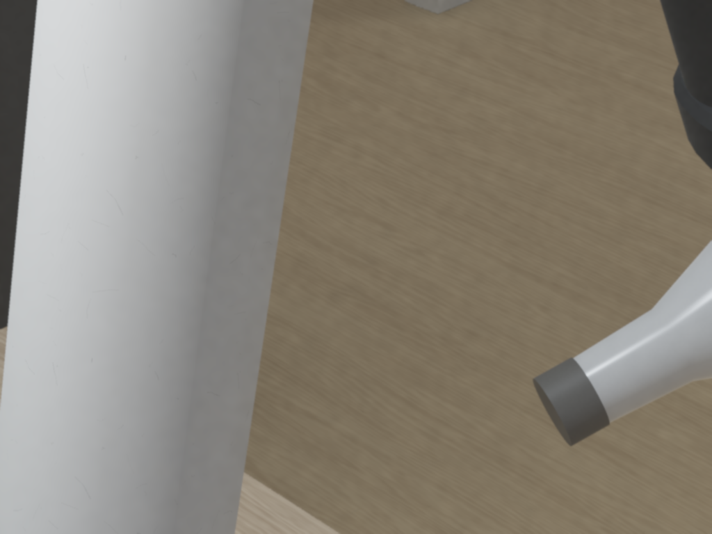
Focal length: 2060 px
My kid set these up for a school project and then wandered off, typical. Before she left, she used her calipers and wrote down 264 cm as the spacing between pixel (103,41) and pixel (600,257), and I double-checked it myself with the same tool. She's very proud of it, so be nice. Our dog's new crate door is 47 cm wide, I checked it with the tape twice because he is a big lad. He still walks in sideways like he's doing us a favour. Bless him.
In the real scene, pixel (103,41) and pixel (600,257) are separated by 264 cm, point to point.
